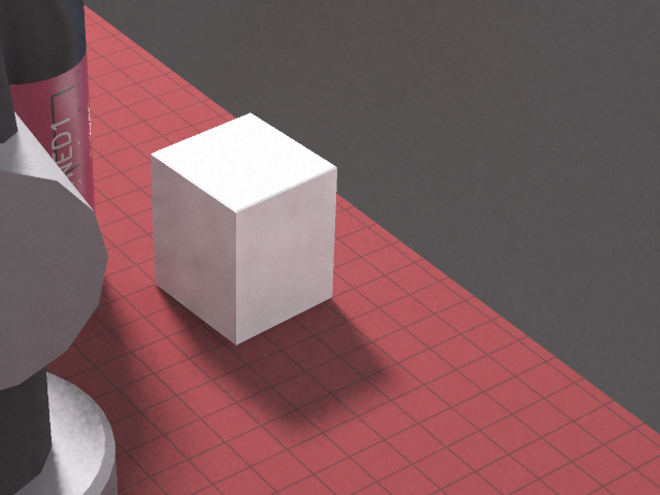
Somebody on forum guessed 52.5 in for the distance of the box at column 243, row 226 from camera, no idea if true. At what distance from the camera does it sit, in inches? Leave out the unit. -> 31.9
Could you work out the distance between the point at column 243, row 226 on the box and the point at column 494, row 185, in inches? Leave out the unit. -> 75.9
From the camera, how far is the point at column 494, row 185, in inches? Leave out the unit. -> 106.8
